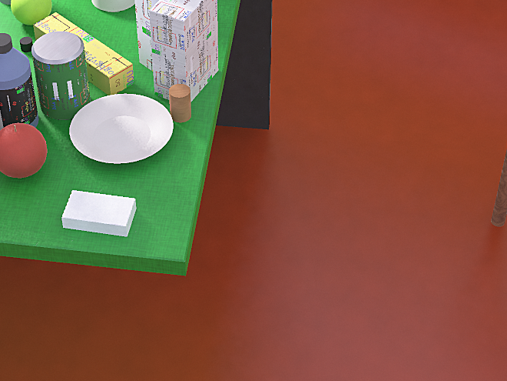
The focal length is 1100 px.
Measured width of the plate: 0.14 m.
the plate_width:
0.14 m
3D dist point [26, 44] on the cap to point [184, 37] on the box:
0.3 m
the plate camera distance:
1.52 m
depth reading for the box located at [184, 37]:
1.46 m
